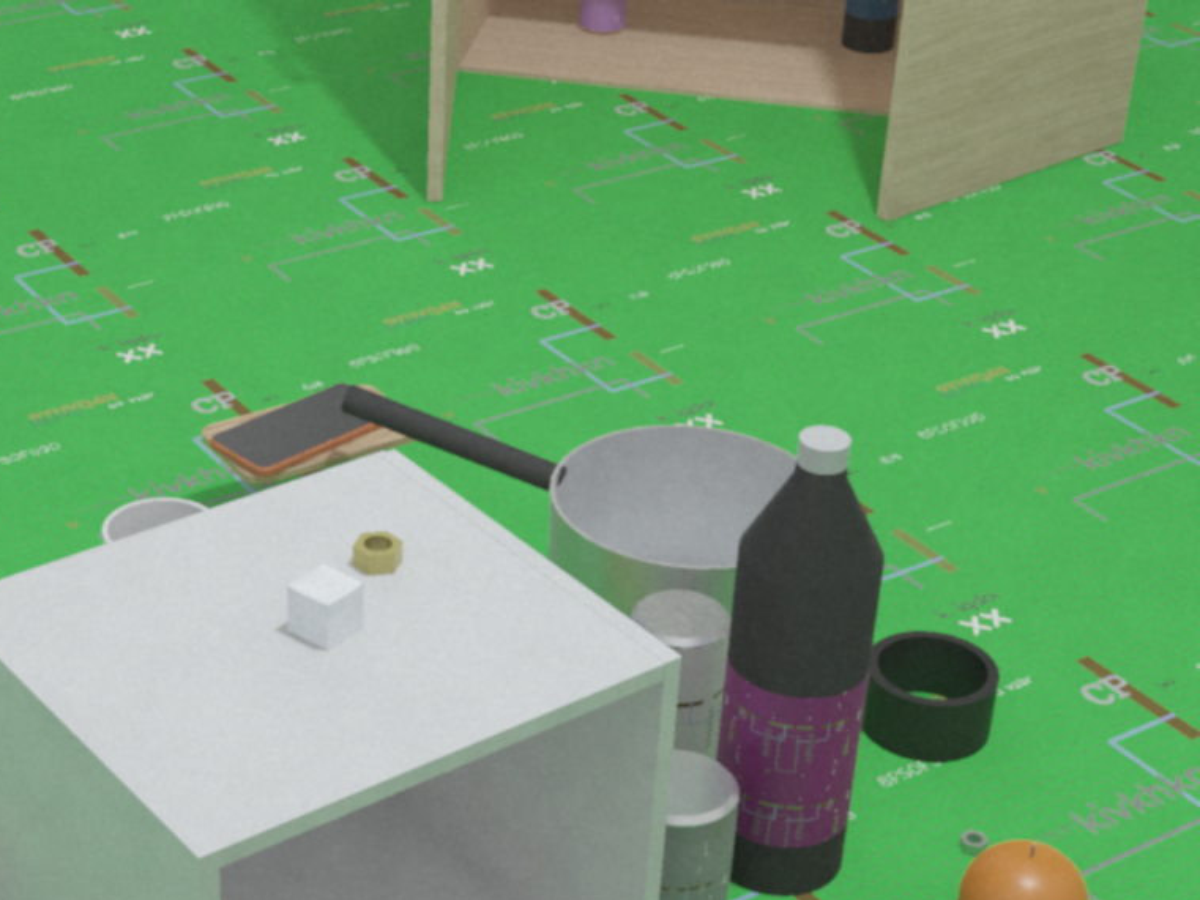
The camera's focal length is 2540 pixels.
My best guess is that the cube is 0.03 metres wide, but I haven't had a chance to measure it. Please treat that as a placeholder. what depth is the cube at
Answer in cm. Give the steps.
Real size ≈ 4.1 cm
Edges: (287, 606), (363, 606)
Size in pixels = 363 − 287 = 76 px
Distance from the camera = focal length × real size / size in pixels = 2540 × 4.1 / 76 = 137.0 cm
